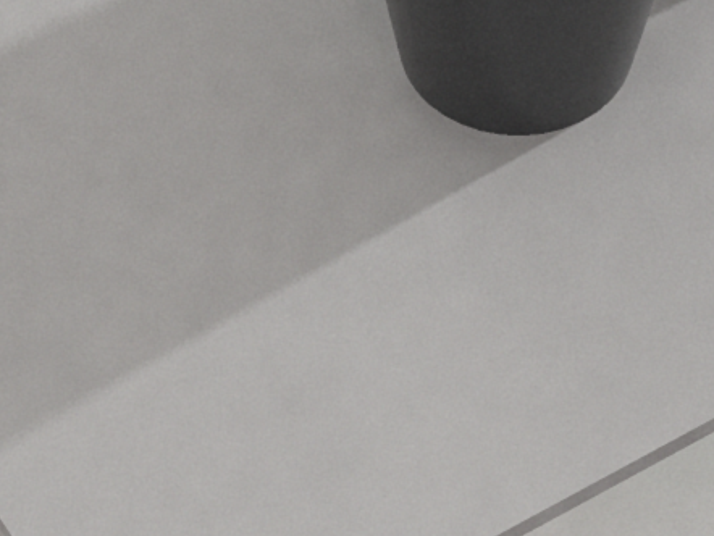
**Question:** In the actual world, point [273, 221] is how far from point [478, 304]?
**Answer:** Looks like 0.055 m.

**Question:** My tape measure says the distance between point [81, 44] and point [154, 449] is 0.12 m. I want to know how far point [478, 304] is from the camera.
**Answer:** Depth: 0.827 m.

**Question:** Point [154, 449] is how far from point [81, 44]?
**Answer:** It comes to 0.12 m.

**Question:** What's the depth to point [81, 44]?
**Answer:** 0.874 m from the camera.

